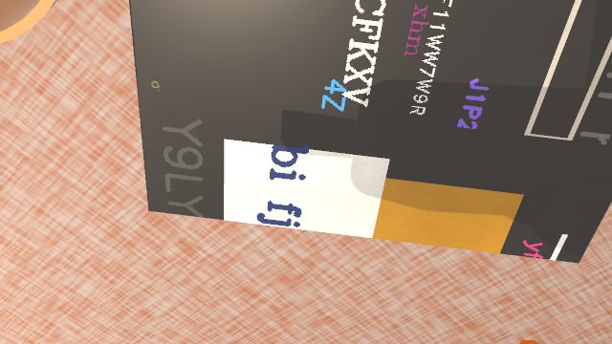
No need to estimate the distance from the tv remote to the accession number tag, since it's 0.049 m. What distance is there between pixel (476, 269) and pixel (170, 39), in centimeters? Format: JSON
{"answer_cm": 24.2}
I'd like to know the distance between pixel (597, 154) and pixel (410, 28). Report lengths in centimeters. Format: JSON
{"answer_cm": 8.4}
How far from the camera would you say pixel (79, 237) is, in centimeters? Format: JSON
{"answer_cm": 34.3}
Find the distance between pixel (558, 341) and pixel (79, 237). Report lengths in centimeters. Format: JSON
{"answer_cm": 32.8}
